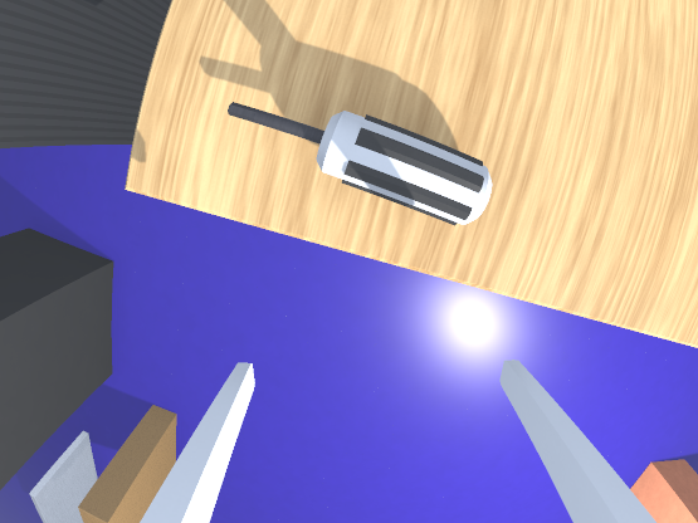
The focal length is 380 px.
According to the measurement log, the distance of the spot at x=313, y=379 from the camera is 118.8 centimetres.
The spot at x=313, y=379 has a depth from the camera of 118.8 centimetres.
